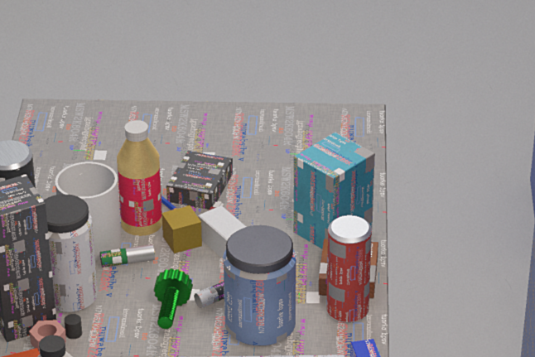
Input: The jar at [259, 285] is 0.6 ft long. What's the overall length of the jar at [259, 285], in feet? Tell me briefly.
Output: 0.6 ft.
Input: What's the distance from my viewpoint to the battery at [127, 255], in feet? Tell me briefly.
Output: 9.9 ft.
